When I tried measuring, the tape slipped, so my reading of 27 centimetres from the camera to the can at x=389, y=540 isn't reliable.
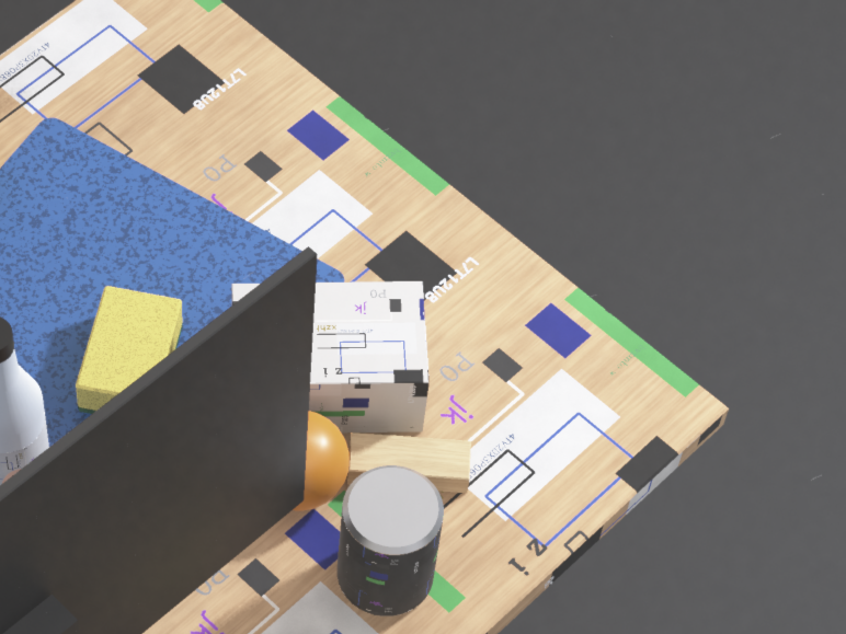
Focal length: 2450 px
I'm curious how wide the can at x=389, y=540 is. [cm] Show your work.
Distance from the camera ≈ 177.6 cm
Edge pixels: (340, 536), (437, 545)
Size in the image = √((437 - 340)² + (545 - 536)²) = 97 px
Real size = distance from the camera · size in the image / focal length = 177.6 · 97 / 2450 = 7.0 cm
